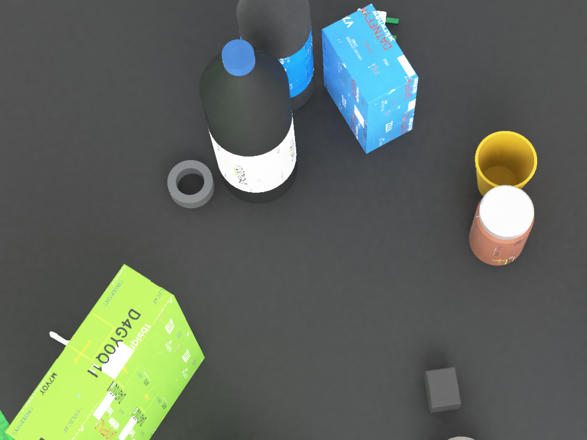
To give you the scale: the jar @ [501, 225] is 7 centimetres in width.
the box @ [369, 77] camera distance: 169 centimetres
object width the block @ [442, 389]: 4 centimetres
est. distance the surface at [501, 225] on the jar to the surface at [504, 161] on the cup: 17 centimetres
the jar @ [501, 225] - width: 7 centimetres
